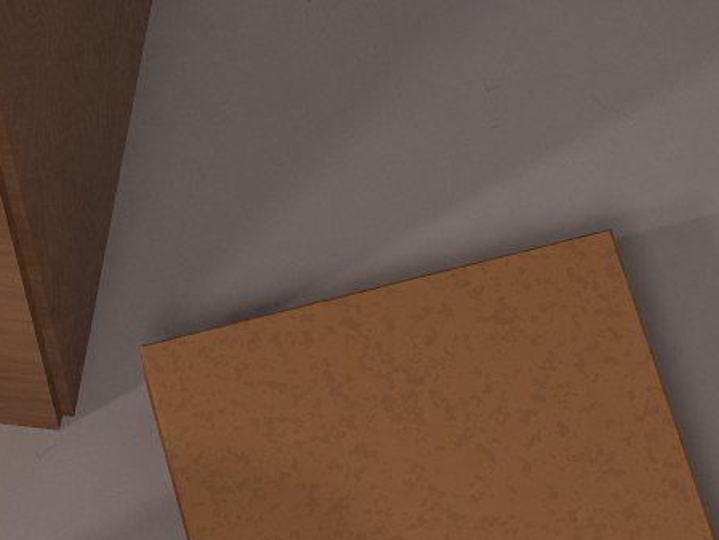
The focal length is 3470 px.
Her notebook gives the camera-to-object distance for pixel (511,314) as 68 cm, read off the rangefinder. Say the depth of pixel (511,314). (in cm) 68 cm
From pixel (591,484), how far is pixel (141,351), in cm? 9.2 cm
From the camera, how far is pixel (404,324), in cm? 68 cm
